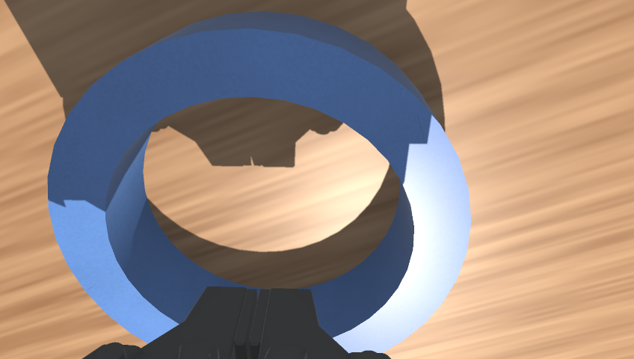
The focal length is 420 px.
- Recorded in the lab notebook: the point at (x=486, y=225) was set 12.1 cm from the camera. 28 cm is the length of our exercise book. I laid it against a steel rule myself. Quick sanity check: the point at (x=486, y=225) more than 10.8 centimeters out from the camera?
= yep
